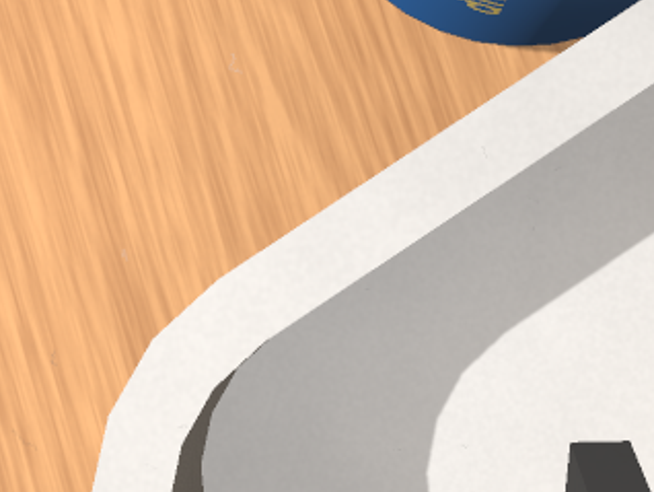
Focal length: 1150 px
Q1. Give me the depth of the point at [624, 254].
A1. That's 14 cm.

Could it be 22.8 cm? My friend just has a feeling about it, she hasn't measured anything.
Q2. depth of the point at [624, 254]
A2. It's roughly 14 cm from the lens.

